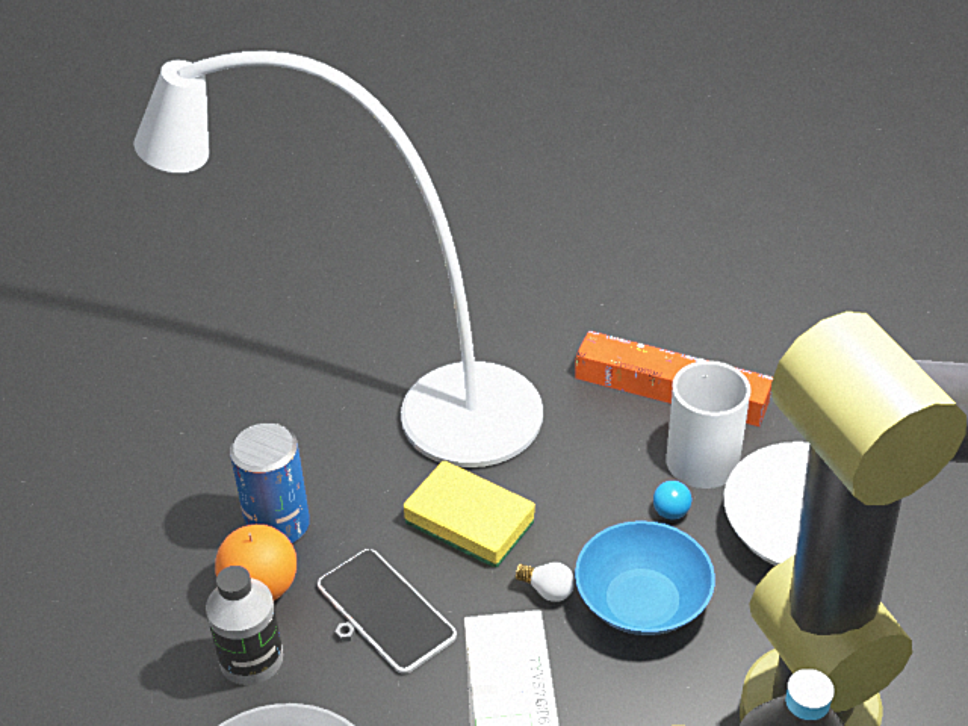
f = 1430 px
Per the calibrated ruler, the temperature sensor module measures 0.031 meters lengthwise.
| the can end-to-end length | 0.1 meters |
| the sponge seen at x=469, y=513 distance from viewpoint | 1.5 meters |
